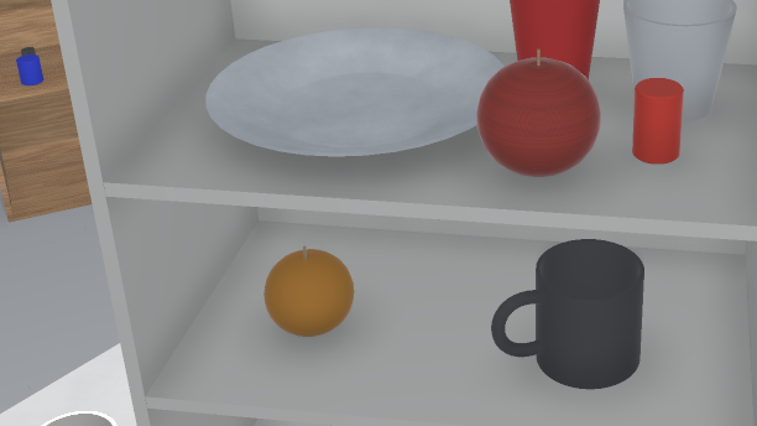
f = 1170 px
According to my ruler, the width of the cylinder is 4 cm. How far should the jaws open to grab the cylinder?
4 cm

